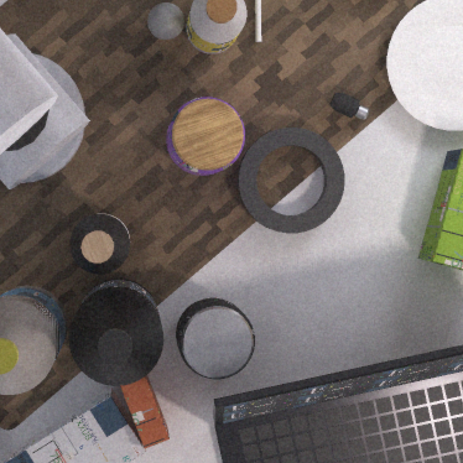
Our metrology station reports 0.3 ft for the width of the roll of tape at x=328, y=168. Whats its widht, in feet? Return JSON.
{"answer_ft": 0.3}
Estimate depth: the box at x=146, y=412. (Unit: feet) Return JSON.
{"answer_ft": 3.7}
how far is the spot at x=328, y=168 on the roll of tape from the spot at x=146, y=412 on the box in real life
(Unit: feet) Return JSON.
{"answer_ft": 0.9}
